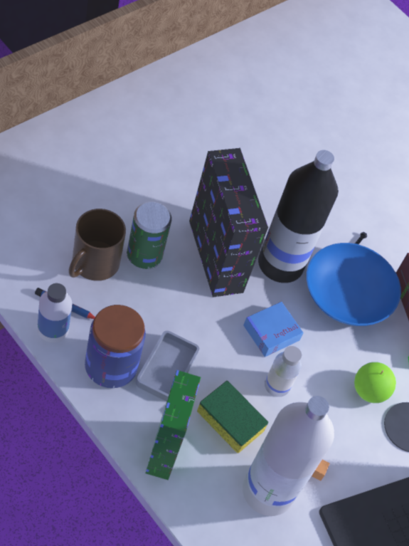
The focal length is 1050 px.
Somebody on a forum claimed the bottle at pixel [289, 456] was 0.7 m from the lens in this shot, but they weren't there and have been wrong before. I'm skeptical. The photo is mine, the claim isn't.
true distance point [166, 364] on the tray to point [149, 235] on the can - 0.2 m
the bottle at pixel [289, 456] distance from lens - 1.5 m
